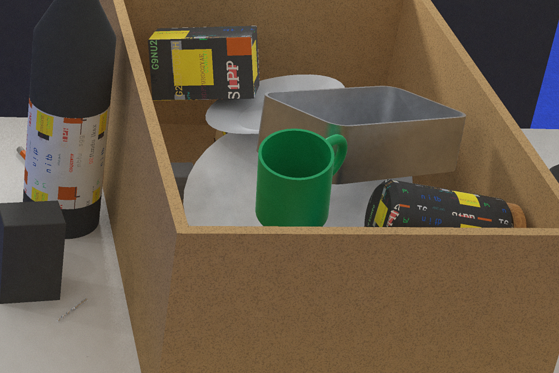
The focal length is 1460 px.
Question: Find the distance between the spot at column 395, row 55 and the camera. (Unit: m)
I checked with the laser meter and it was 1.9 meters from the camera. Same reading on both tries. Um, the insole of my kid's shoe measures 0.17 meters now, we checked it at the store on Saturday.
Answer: 1.9 meters

